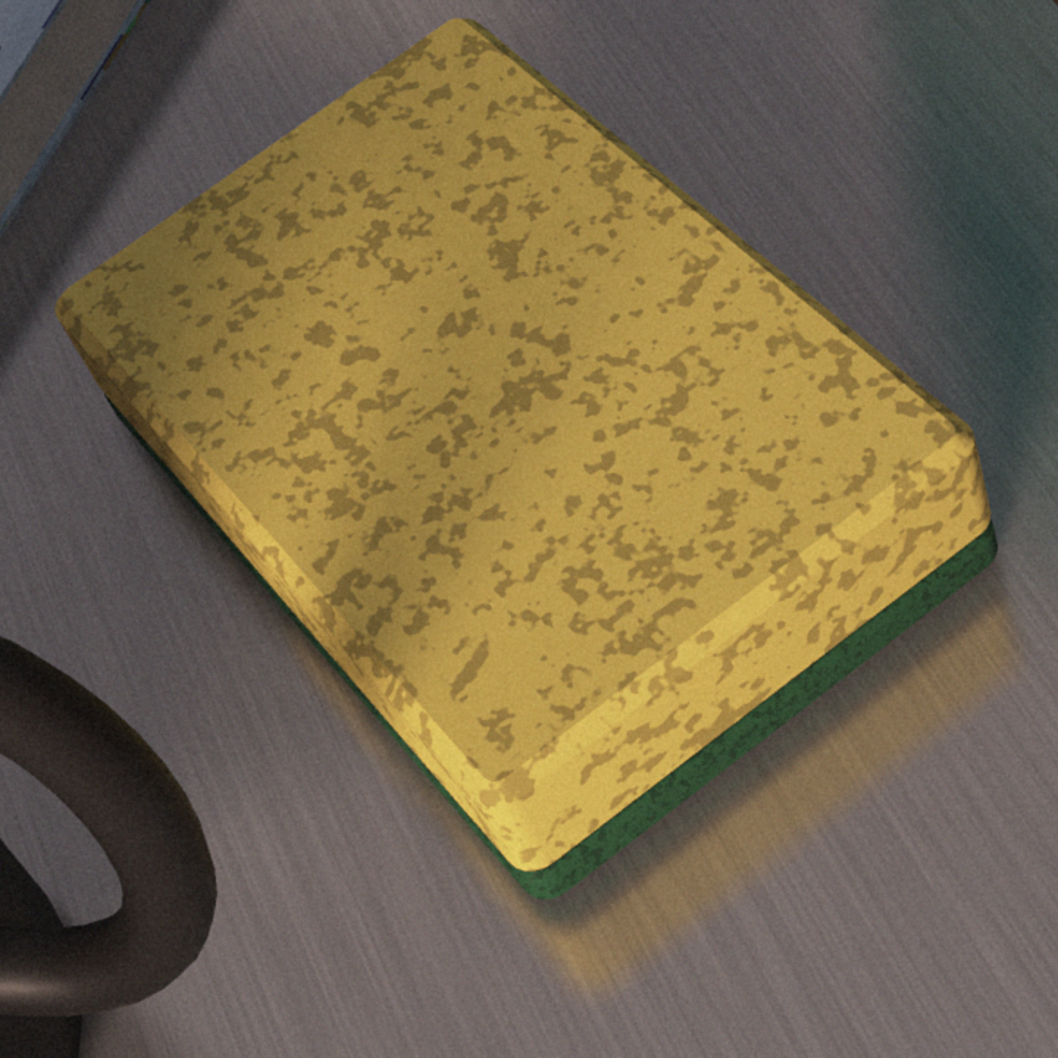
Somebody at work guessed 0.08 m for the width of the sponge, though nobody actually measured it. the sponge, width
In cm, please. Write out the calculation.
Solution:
Distance ≈ 34.1 cm
Edge pixels: (298, 625), (743, 241)
Apparent size = √((743 - 298)² + (625 - 241)²) = 588 px
Focal length ≈ 2720 px
True size = distance × apparent size / focal length = 34.1 × 588 / 2720 = 7.4 cm
